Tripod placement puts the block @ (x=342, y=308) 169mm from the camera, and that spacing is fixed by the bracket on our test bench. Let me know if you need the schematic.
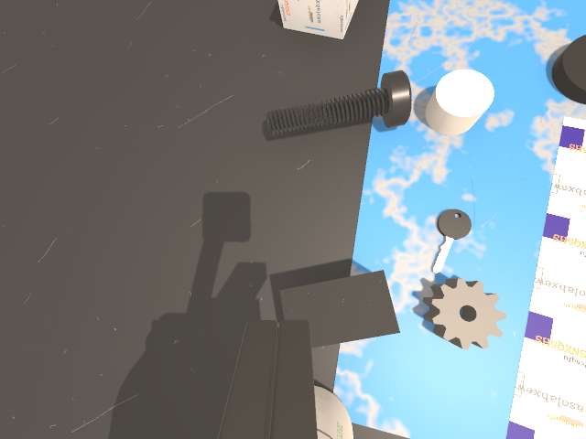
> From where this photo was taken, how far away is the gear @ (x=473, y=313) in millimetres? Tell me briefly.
Depth: 186mm.
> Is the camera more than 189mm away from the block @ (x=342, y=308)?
Nope
